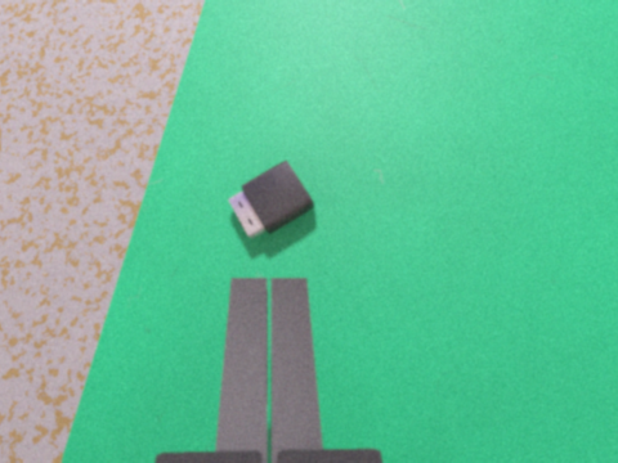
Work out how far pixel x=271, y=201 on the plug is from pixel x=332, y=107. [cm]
Around 5.4 centimeters, point to point.
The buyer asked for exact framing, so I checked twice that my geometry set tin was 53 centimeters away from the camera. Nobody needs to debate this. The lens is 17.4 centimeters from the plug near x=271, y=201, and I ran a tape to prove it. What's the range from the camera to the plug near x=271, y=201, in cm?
Depth: 17.4 centimeters.
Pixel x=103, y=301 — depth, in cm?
18.1 centimeters.
